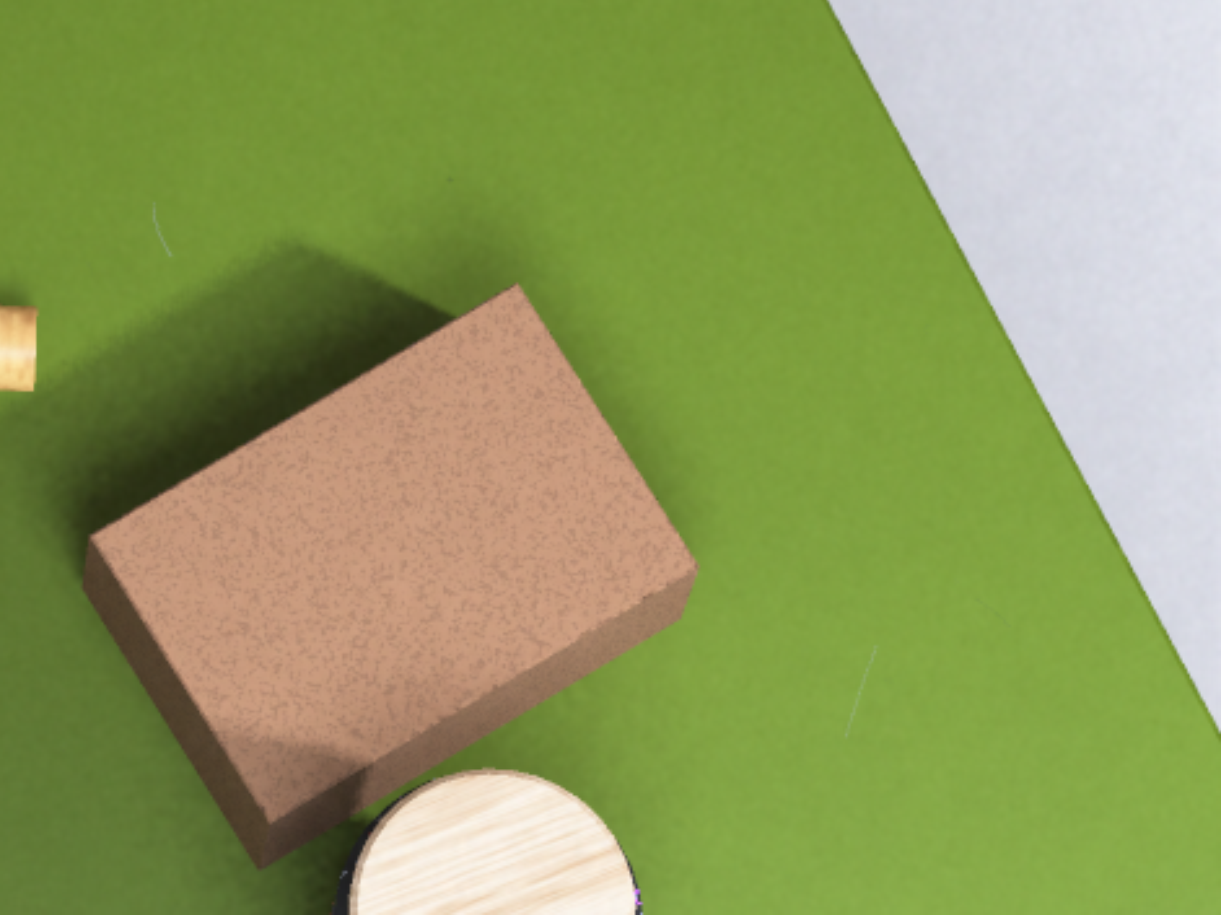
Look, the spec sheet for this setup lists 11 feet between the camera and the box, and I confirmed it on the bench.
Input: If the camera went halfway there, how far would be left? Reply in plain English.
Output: It works out to 5.5 feet.
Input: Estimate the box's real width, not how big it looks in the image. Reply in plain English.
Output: 0.4 feet
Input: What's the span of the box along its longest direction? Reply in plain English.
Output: 0.5 feet end to end.
